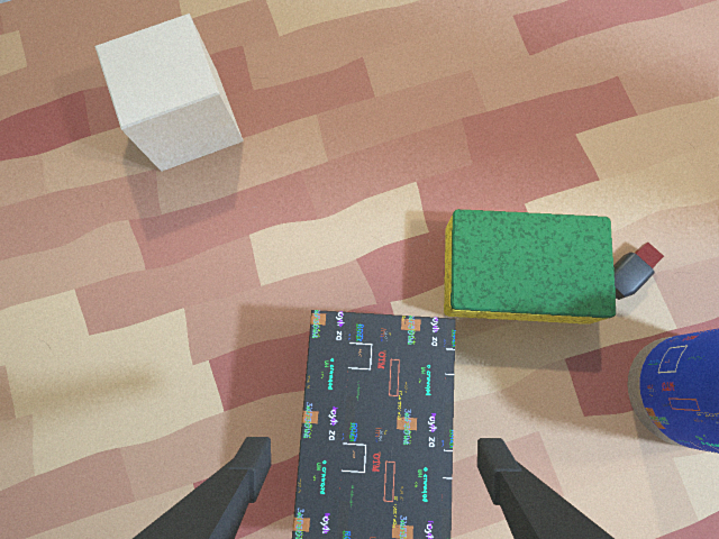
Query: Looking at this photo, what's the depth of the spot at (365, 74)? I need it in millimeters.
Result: 378 mm.
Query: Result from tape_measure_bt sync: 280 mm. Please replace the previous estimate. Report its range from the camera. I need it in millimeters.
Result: Depth: 280 mm.
